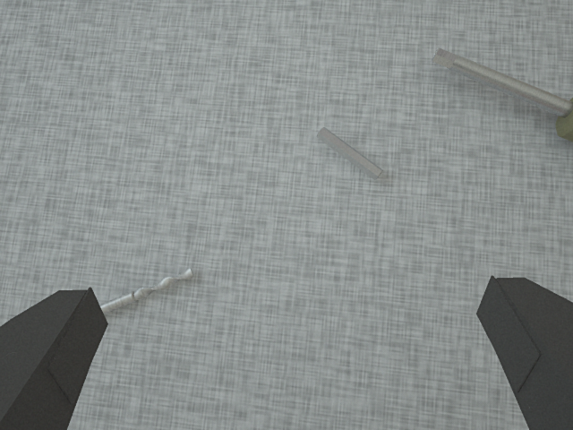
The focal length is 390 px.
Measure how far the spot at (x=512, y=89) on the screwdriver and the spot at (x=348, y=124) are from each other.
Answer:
8 centimeters.
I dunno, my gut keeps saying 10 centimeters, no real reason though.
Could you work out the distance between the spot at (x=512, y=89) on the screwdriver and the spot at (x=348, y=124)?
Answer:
8 centimeters.
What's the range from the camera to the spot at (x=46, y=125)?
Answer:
22 centimeters.
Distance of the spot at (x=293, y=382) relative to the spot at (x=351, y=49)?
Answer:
18 centimeters.
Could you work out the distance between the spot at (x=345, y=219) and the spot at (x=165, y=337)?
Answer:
11 centimeters.
